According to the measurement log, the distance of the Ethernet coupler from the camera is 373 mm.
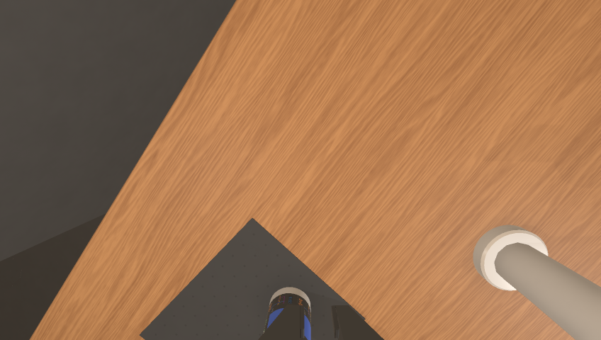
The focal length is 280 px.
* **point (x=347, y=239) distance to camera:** 399 mm
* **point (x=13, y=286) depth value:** 1208 mm
